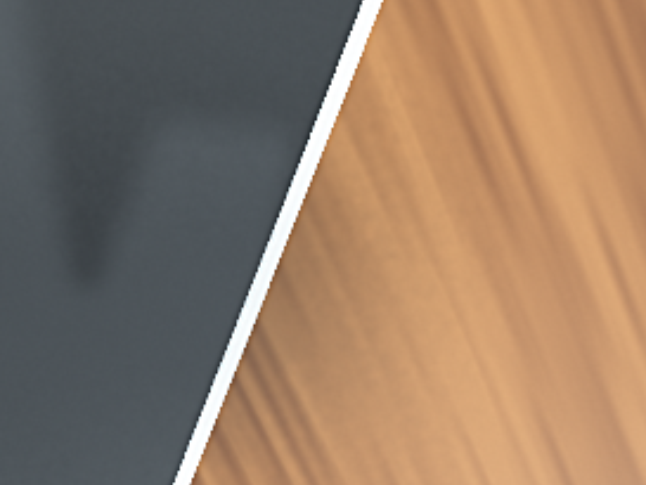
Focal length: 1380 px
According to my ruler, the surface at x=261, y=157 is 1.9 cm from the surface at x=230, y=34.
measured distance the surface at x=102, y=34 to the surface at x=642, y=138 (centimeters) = 8.3
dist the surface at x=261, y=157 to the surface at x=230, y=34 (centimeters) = 1.9
